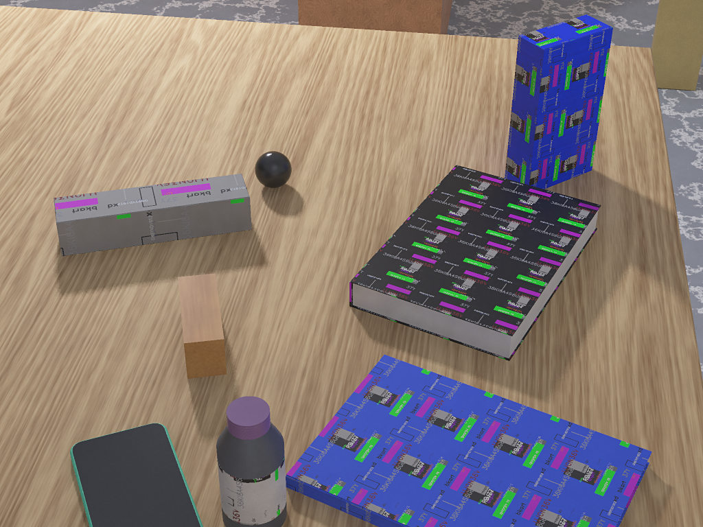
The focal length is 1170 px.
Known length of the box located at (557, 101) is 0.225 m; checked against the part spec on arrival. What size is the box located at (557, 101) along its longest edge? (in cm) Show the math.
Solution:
True size = 22.5 cm, as given
So the length is 22.5 cm.
